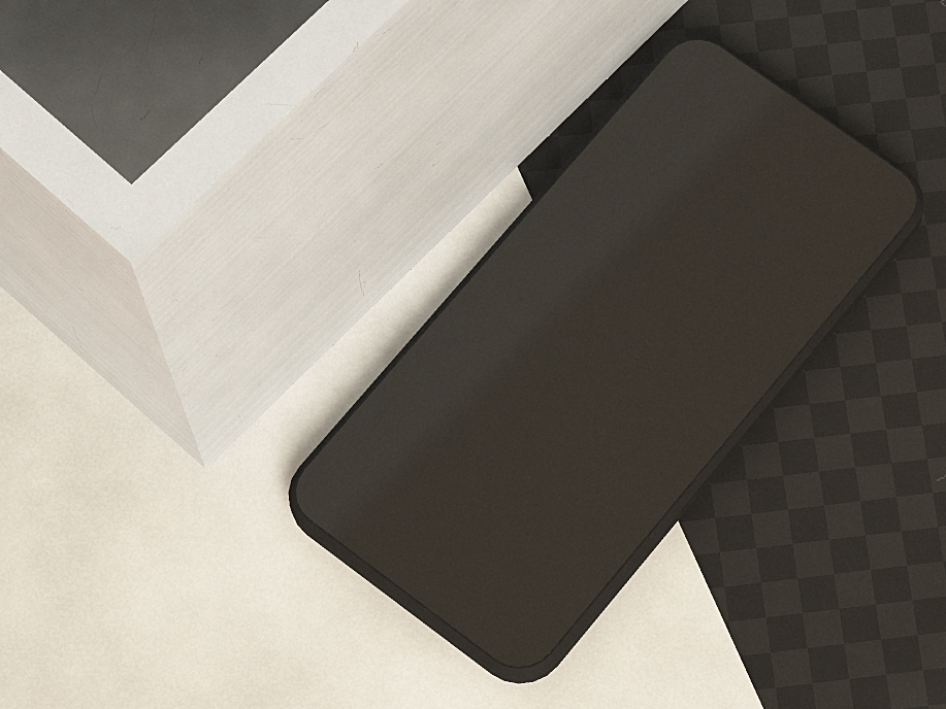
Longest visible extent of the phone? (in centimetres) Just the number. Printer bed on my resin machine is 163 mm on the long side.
15.9
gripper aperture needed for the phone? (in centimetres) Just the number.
7.7
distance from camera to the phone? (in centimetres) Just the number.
84.1
